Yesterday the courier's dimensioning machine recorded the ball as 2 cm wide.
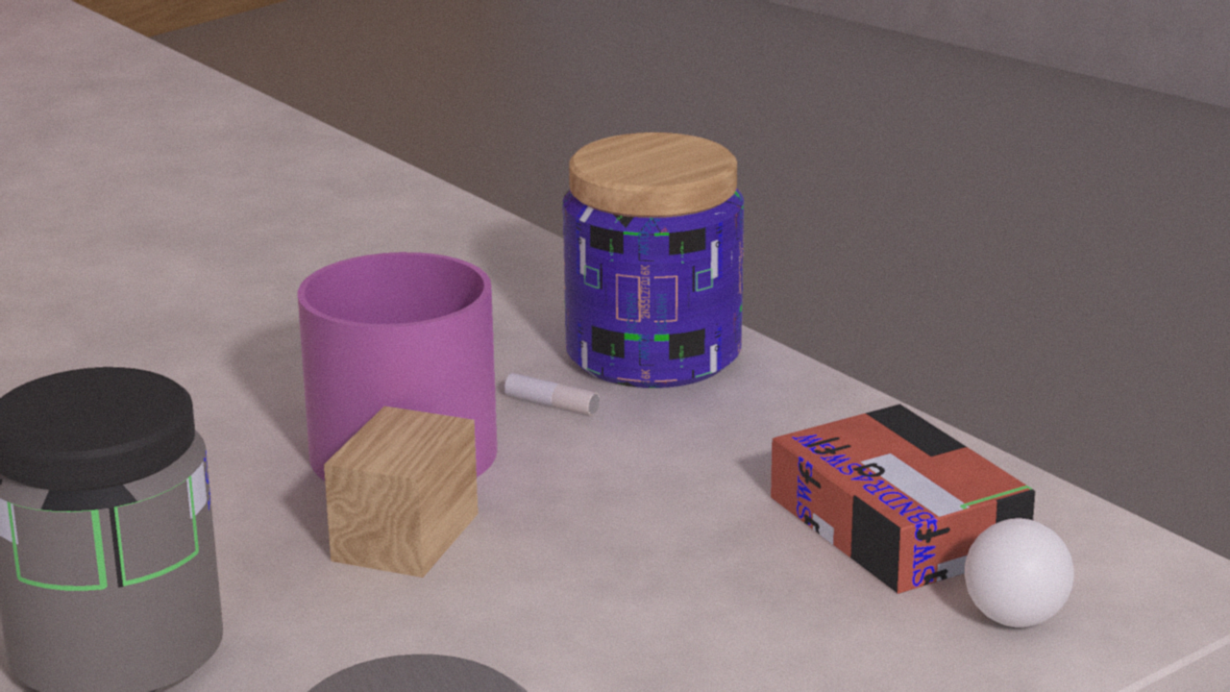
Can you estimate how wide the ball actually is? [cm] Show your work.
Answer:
Actual size = 2.0 cm, as given
Answer: 2.0 cm
